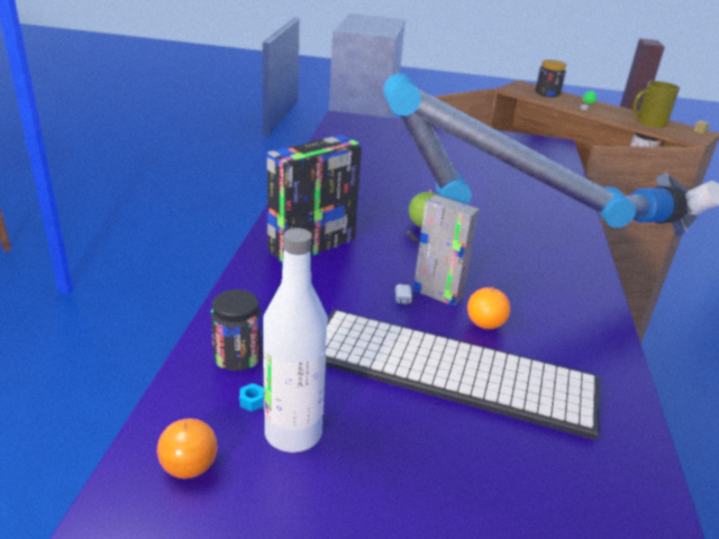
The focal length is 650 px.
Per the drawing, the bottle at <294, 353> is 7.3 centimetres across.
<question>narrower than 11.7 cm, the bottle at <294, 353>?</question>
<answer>Yes.</answer>
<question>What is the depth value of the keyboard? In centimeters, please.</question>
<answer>The camera is 98.1 cm from the keyboard.</answer>
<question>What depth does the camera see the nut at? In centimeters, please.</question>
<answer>The camera is 90 cm from the nut.</answer>
